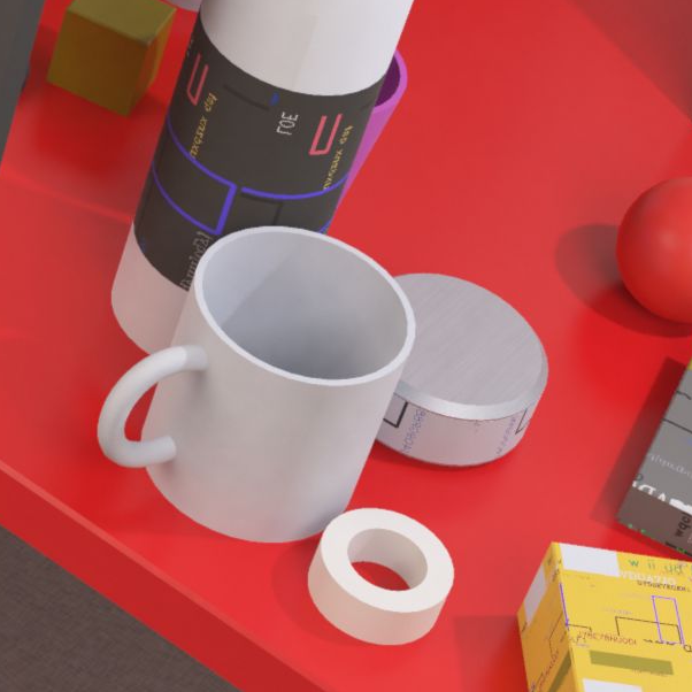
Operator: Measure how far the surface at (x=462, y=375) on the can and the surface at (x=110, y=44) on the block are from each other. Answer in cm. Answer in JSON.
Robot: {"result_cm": 22.8}
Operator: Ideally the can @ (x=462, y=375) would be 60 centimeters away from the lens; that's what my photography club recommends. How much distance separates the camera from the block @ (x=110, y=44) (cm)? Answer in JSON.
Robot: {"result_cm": 131.4}
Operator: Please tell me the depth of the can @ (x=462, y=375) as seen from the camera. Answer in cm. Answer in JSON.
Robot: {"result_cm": 121.9}
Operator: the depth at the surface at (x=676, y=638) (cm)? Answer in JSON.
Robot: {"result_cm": 113.2}
